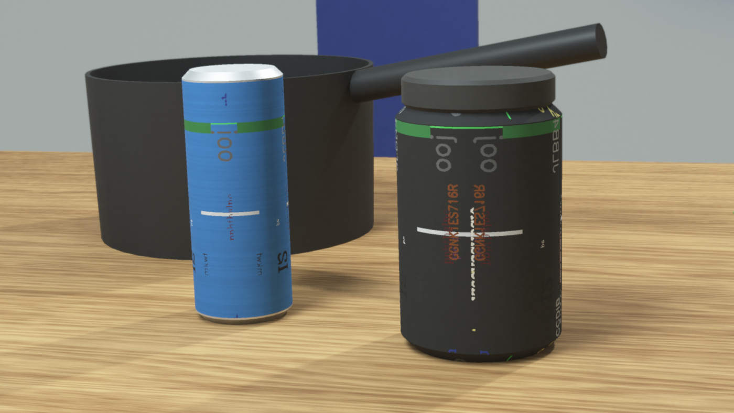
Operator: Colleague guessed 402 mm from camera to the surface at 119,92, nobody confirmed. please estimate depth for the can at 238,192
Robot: 648 mm.
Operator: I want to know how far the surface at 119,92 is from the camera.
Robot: 806 mm.
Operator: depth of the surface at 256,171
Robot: 649 mm.
